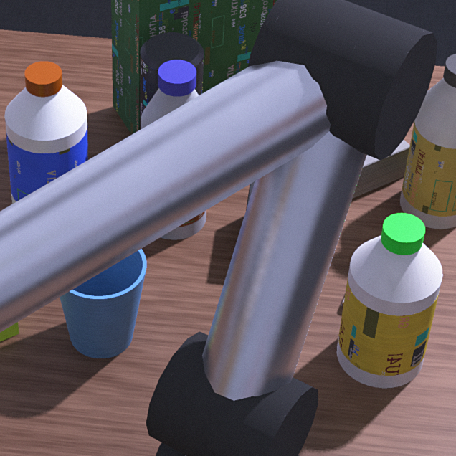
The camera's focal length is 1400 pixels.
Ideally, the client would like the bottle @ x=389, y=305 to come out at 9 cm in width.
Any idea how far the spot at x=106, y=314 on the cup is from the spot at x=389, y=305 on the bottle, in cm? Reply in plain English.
~21cm
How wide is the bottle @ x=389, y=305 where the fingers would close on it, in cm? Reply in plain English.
It's about 6.6cm across.
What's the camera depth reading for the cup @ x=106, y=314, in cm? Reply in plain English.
105.5cm.
